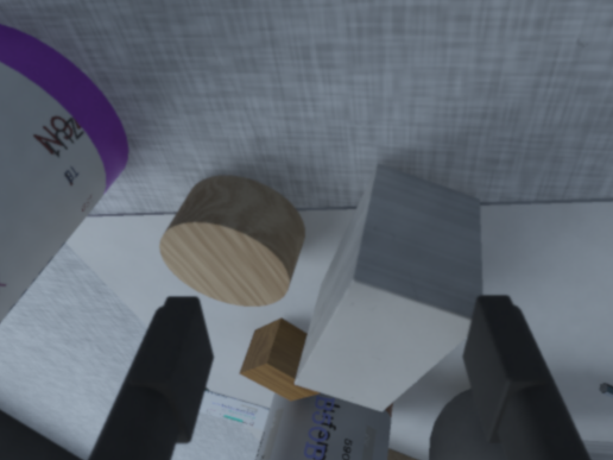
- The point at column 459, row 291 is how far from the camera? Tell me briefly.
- Depth: 111mm.
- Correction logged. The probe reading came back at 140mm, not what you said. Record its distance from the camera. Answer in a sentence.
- The camera is 140mm from the point at column 459, row 291.
